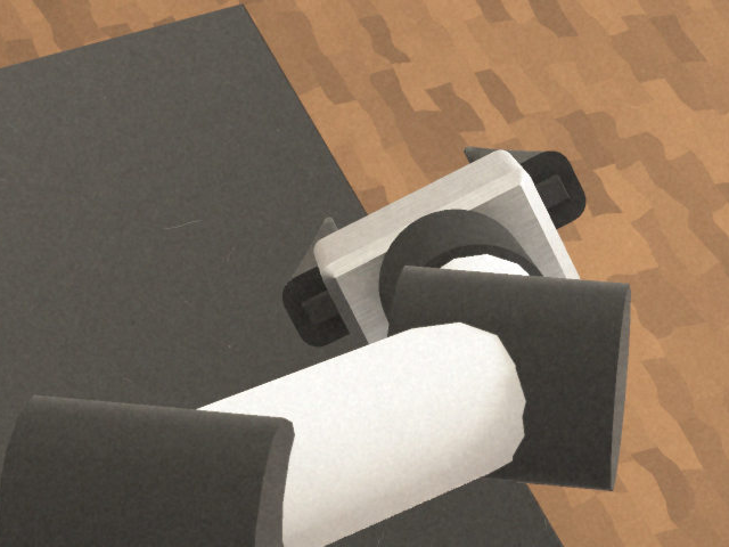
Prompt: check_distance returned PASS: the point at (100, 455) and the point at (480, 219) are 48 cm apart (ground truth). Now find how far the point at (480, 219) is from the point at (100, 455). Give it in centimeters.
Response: 48 cm

